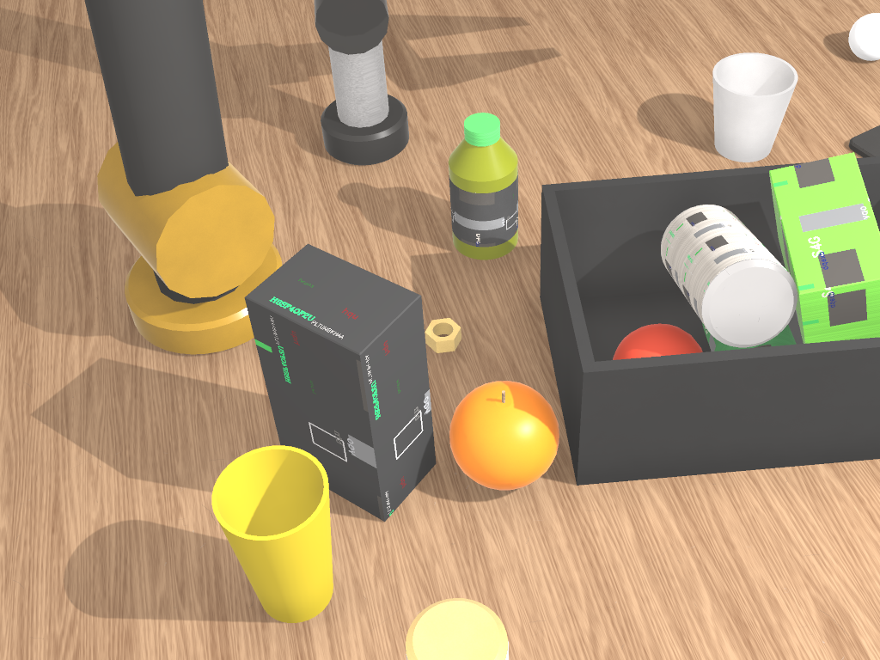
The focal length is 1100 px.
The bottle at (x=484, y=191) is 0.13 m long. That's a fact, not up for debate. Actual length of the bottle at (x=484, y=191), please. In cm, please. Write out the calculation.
True size = 13.0 cm (your figure)
There's nothing to calculate: the length is 13.0 cm.
